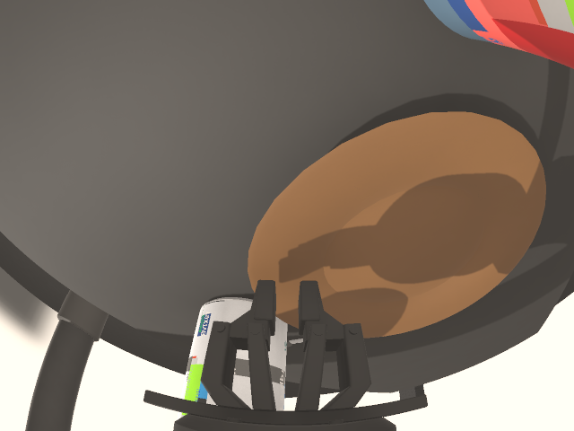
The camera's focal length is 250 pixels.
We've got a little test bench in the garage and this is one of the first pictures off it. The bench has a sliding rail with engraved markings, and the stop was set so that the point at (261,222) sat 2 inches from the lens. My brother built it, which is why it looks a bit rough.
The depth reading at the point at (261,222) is 2 inches.
